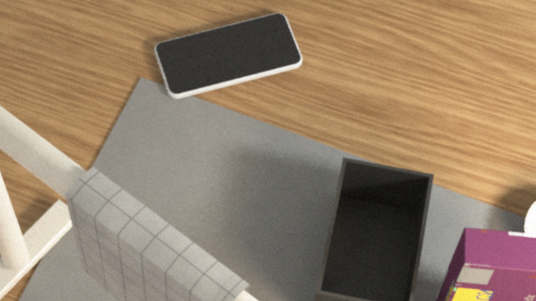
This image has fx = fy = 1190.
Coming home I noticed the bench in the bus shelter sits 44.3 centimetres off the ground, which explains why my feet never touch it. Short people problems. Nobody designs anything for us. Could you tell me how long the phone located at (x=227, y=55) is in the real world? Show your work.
Distance ≈ 134.9 cm
Edges: (161, 72), (294, 38)
Size in the image = √((294 - 161)² + (72 - 38)²) = 137 px
Actual size = distance · size in the image / focal length = 134.9 · 137 / 1190 = 15.5 cm
